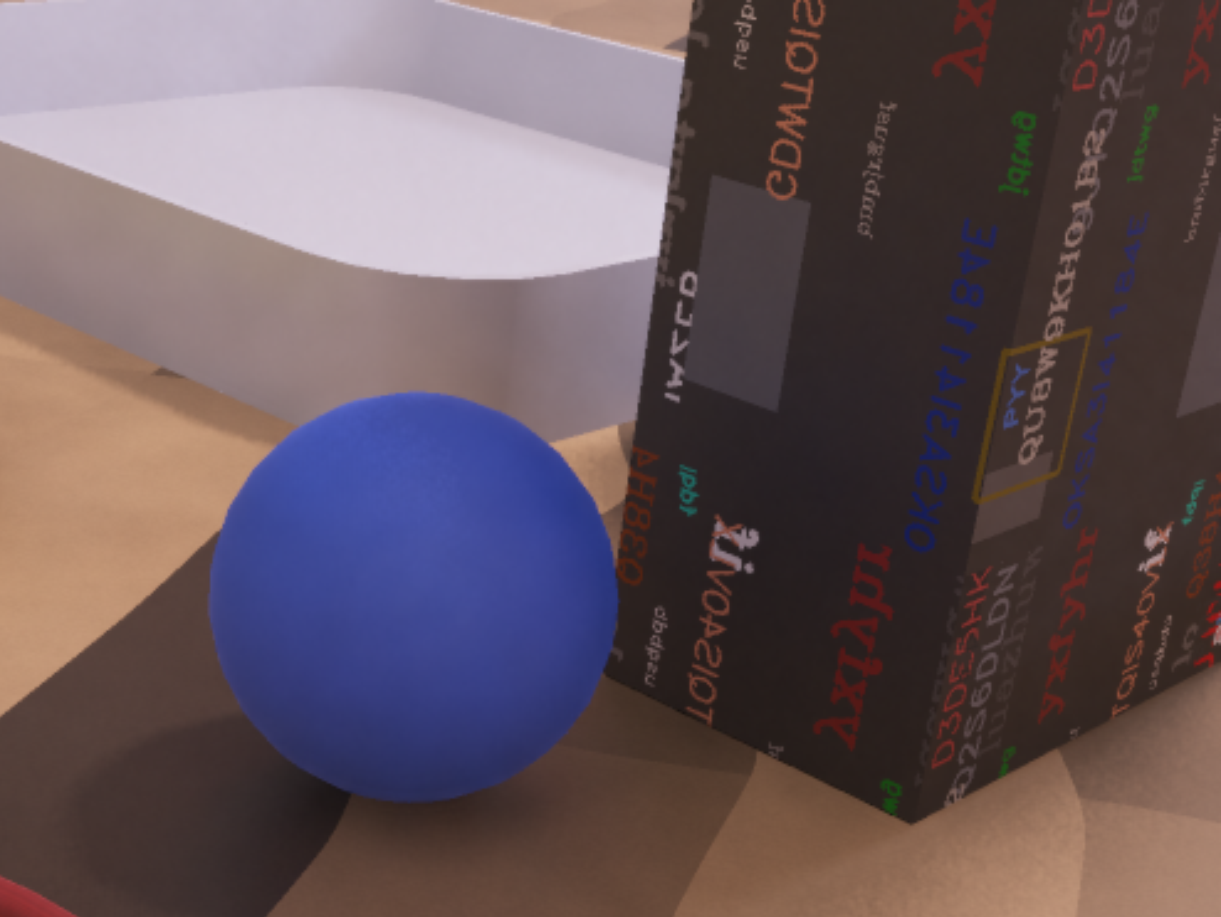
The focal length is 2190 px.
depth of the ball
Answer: about 27.7 cm
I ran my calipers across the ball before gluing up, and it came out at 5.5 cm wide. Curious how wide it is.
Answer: 5.5 cm
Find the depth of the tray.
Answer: about 67.2 cm
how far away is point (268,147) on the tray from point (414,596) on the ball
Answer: about 42 cm
